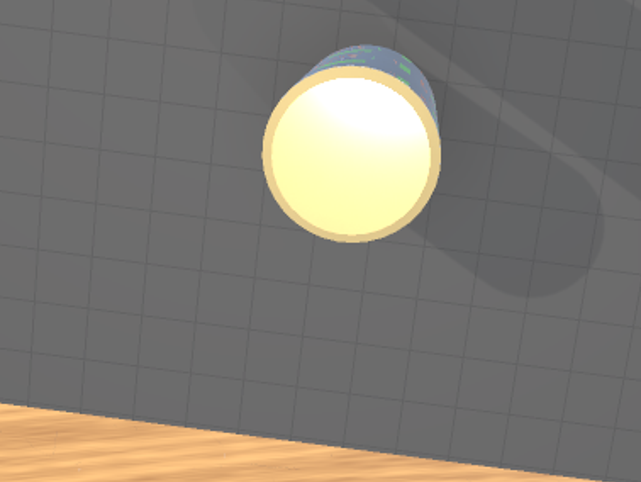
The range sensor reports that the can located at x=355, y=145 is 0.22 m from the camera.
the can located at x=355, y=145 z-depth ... 0.22 m
